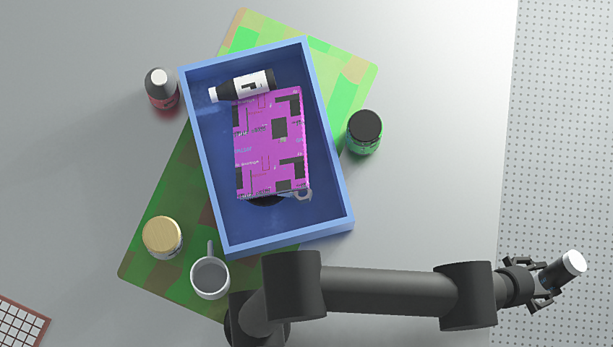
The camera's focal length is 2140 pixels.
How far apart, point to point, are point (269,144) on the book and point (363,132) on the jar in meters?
0.19 m
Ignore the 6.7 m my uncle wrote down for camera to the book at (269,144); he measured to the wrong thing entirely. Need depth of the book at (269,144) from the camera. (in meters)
4.17 m
